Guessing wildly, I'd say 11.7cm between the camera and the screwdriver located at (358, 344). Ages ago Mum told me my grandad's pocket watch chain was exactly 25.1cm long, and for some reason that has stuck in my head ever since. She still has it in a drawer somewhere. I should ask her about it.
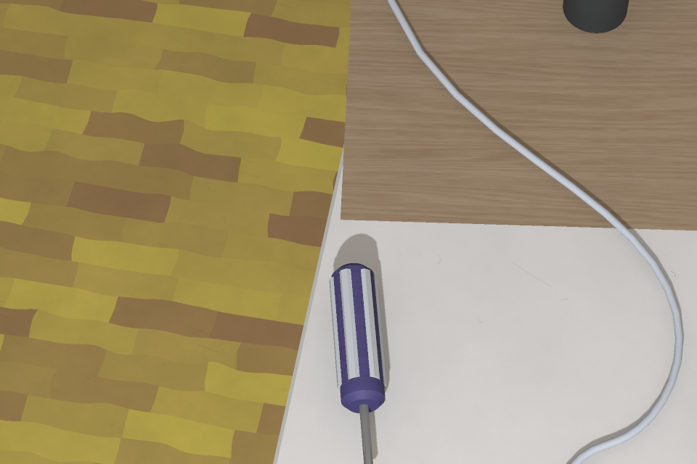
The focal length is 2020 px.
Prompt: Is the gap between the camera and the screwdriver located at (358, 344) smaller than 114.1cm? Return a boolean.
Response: true

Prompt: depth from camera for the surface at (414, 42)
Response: about 104.1cm

